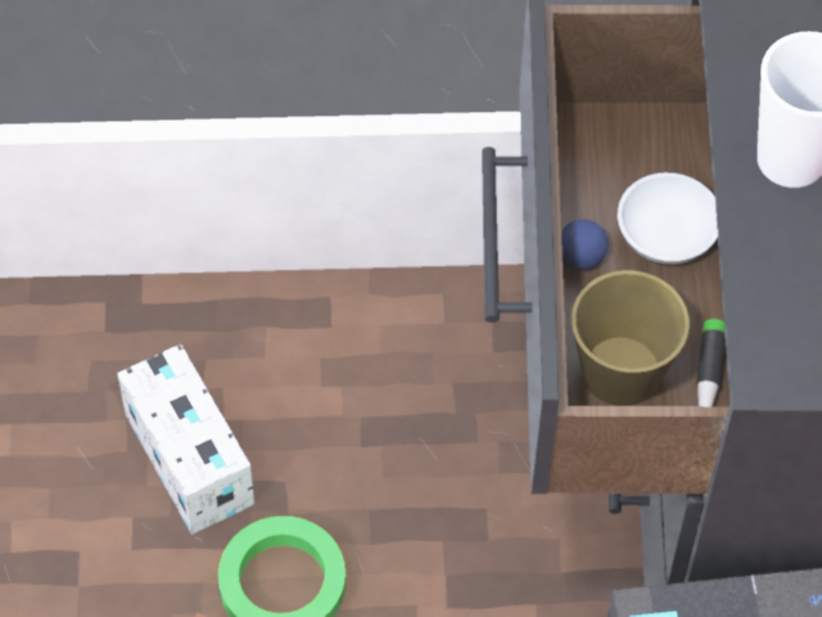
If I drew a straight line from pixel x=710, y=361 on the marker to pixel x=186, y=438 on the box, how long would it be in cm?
51 centimetres.

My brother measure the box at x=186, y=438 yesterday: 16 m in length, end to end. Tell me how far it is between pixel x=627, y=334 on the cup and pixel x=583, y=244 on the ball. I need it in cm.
8 centimetres.

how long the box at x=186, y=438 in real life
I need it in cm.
That 16 m doesn't fit this picture. I'd estimate 16 centimetres.

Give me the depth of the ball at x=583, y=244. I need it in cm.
190 centimetres.

